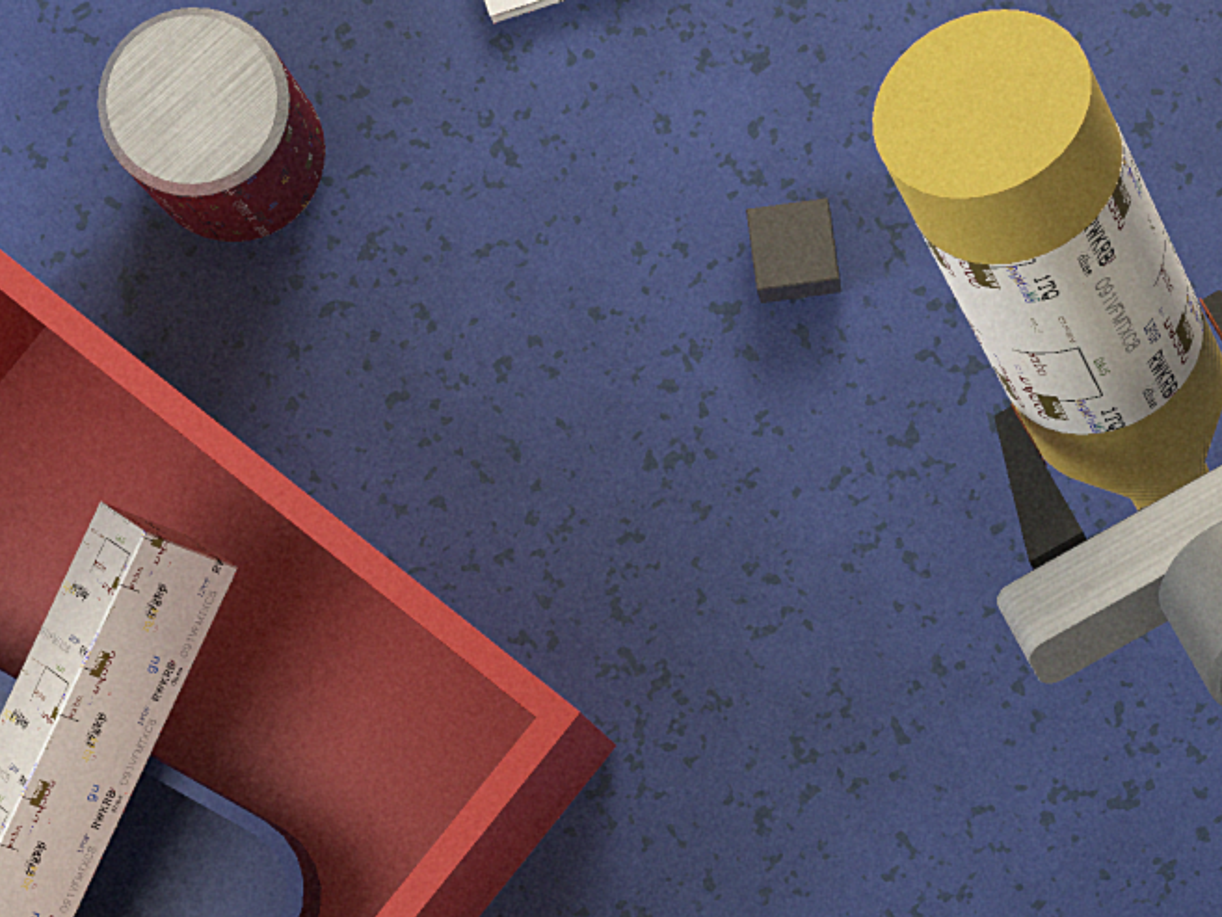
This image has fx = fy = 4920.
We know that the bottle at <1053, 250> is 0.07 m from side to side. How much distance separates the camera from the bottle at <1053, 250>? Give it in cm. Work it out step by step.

Actual span = 7.0 cm (as stated)
Endpoints: (962, 306), (1155, 210)
Span in the image = √((1155 − 962)² + (306 − 210)²) = 216 px
Distance from the camera = focal length × actual span ÷ span in the image = 4920 × 7.0 ÷ 216 = 159.4 cm
